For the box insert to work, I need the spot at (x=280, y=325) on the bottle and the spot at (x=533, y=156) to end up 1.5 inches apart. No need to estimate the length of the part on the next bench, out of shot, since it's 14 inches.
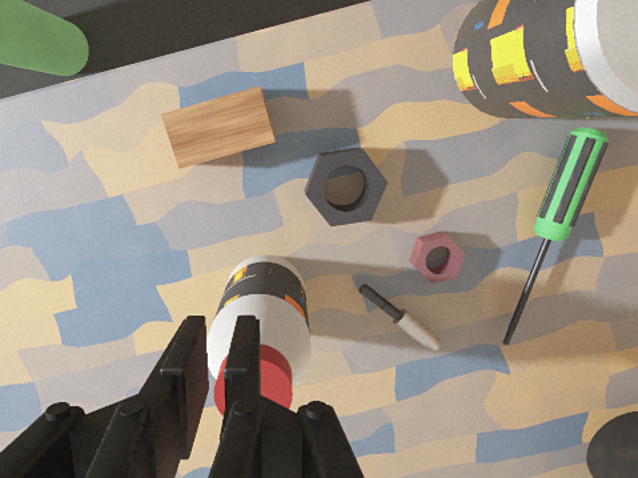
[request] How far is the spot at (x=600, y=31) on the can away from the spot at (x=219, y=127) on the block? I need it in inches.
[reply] around 6.4 inches
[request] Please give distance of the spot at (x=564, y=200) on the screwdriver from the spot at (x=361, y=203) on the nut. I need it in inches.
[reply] around 4.3 inches
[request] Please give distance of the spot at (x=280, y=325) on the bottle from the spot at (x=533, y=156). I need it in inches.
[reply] around 7.1 inches
